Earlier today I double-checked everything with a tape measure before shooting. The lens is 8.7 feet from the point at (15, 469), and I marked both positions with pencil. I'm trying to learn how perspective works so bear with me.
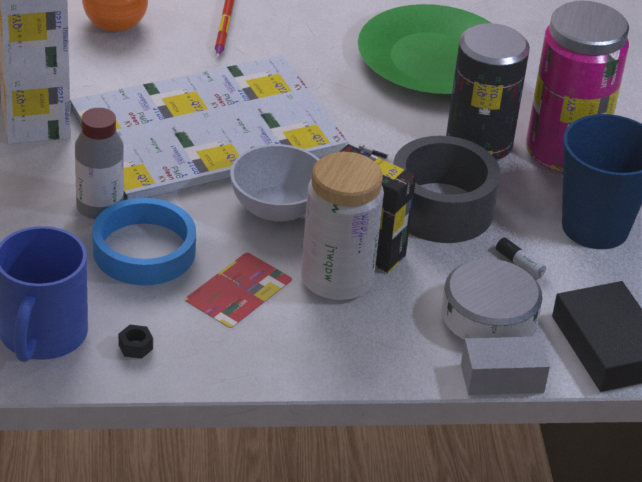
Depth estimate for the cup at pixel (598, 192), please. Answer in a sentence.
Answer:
The depth of the cup at pixel (598, 192) is 5.4 feet.
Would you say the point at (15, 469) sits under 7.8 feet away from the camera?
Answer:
nope
